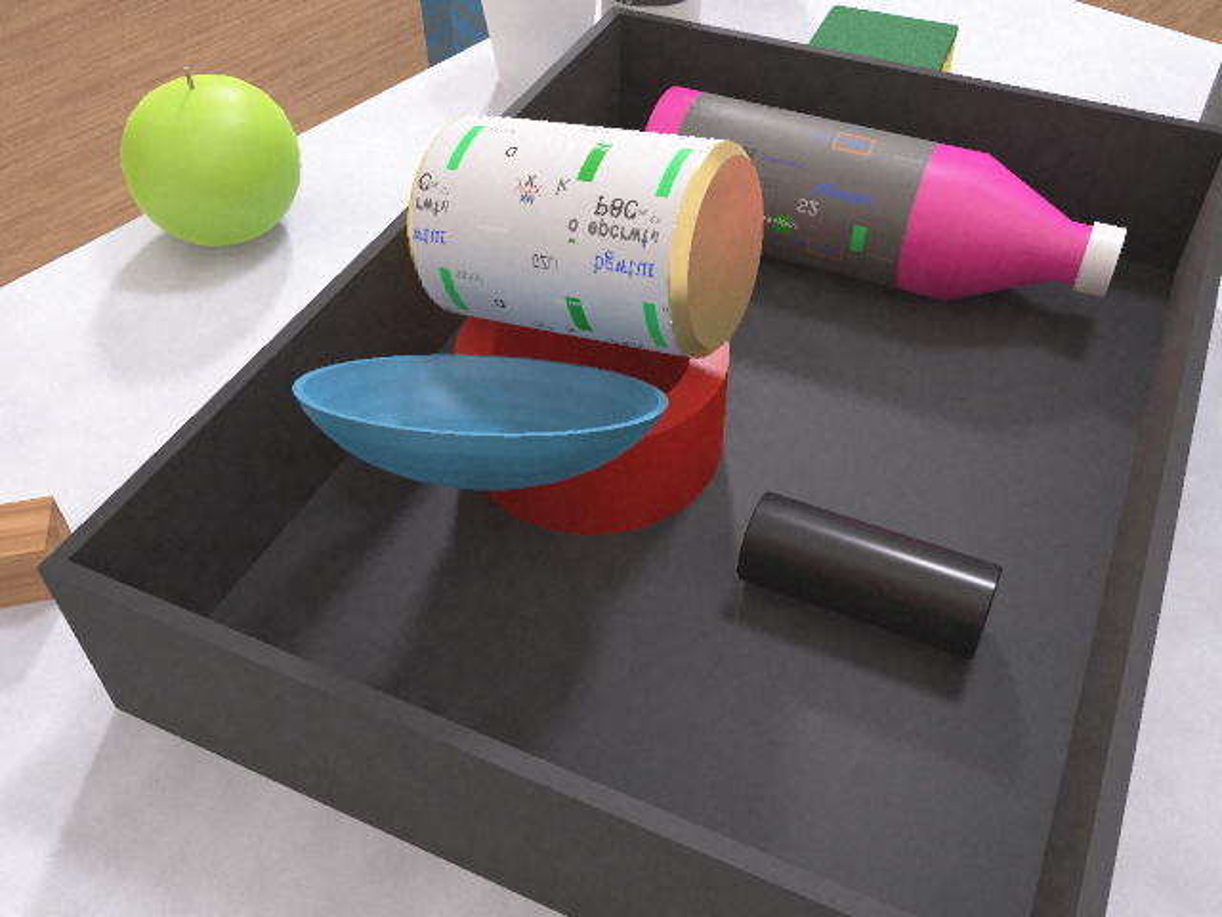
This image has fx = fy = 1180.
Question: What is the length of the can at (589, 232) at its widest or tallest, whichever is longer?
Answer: 125 mm end to end.

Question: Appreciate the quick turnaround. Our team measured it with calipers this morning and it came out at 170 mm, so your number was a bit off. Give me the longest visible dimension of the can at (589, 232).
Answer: I'll go with the given 170 mm.

